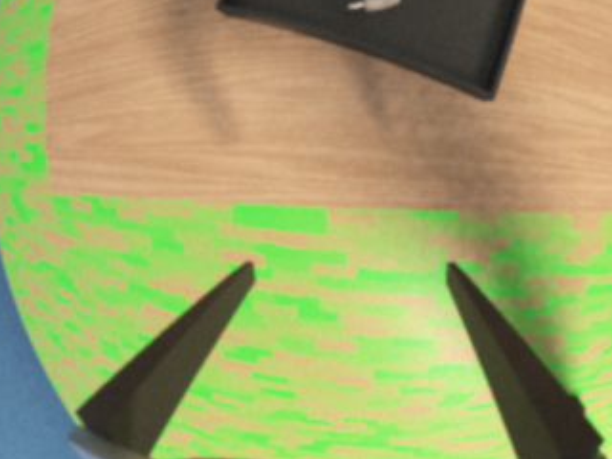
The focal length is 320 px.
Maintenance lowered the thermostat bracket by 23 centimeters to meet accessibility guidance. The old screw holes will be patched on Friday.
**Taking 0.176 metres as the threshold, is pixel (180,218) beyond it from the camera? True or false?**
true

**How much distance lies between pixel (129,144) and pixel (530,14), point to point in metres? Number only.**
0.31

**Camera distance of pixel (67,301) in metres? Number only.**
0.303

